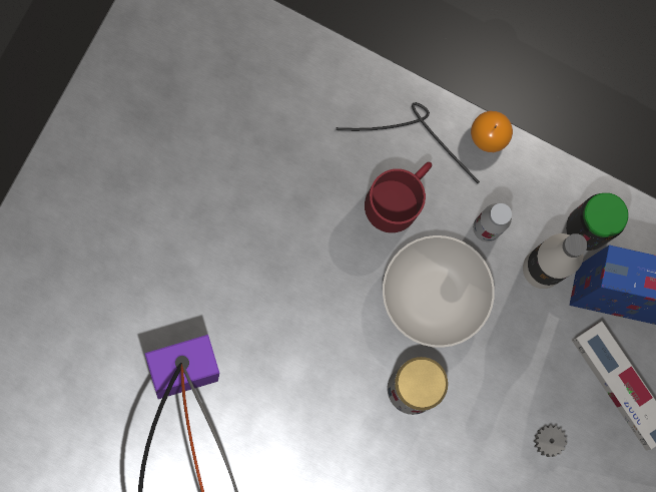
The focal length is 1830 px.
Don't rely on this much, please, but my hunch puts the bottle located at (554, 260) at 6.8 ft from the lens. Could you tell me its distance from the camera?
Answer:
8.2 ft
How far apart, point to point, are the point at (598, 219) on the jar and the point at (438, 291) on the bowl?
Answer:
0.8 ft
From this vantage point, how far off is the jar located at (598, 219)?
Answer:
8.4 ft
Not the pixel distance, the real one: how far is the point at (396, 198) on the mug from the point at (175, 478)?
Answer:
1.7 ft
